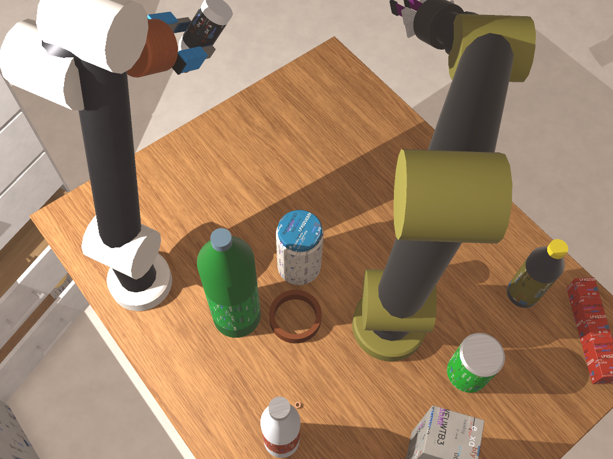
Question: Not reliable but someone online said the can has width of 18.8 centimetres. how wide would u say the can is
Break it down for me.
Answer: Distance: about 108.3 cm
Endpoints: (458, 347), (491, 378)
Span in the image = sqrt((491 - 458)^2 + (378 - 347)^2) = 45 px
Focal length: about 670 px
Actual span = distance * span in the image / focal length = 108.3 * 45 / 670 = 7.3 cm
